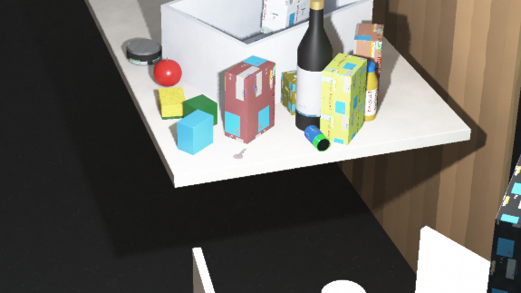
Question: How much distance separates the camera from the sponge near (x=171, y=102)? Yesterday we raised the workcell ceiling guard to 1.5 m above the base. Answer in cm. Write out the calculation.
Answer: Actual span ≈ 5.2 cm
Edge pixels: (159, 104), (182, 102)
Span in the image = √((182 − 159)² + (104 − 102)²) = 23 px
Focal length ≈ 1240 px
Distance = focal length × actual span / span in the image = 1240 × 5.2 / 23 = 280.3 cm
